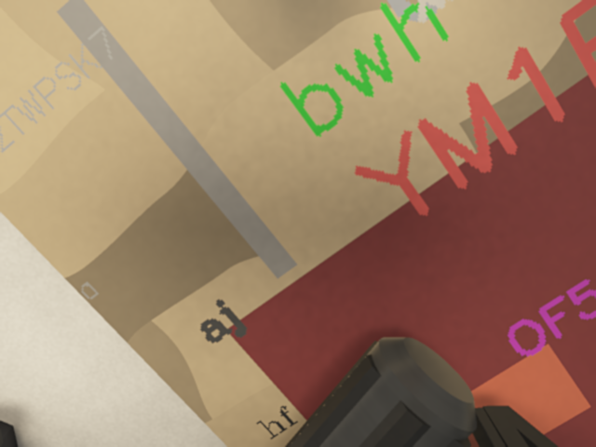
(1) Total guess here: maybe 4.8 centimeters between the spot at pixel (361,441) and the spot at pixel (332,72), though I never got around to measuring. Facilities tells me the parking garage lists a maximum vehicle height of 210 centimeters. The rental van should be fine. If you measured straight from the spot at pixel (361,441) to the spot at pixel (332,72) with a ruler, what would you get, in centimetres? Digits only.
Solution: 6
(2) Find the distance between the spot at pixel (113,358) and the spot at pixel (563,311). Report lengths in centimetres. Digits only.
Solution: 8.7
